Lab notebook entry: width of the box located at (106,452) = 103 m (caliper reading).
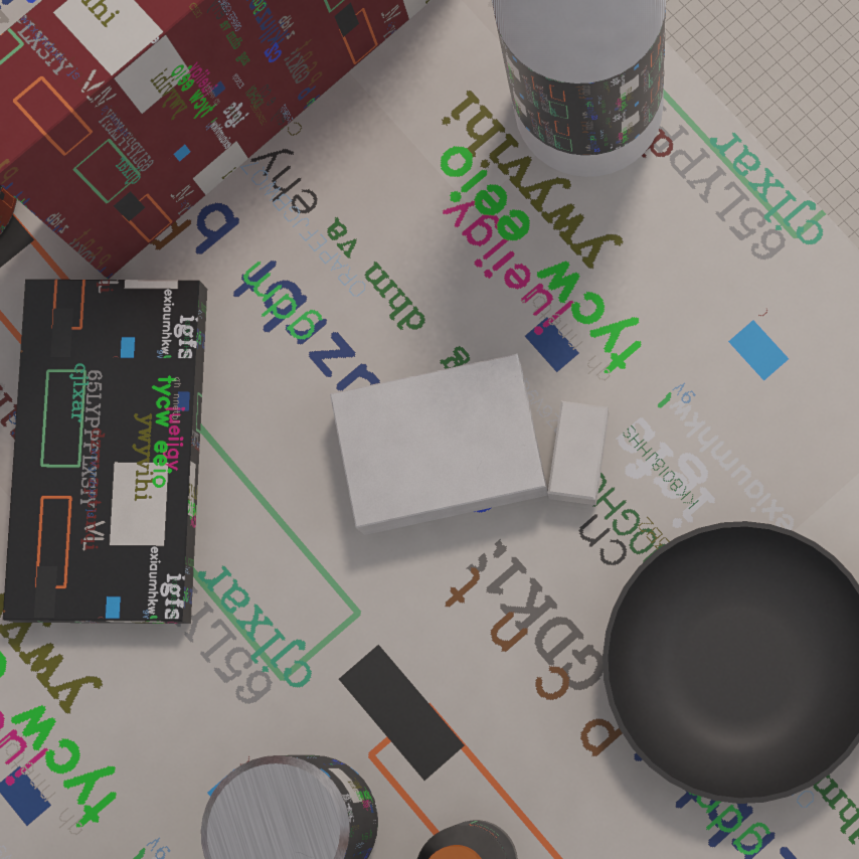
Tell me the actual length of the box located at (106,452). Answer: Approximately 194 mm
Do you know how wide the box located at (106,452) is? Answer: It looks closer to 103 mm, so I'd double-check that 103 m.
